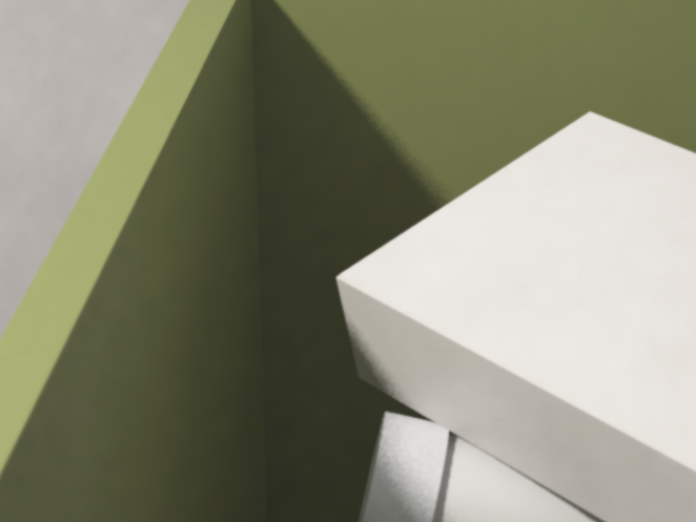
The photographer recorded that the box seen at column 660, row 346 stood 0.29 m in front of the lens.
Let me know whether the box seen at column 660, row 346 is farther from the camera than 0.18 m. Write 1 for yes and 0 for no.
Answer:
1
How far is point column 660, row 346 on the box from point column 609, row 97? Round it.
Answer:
0.1 m
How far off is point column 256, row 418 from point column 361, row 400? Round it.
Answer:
0.02 m
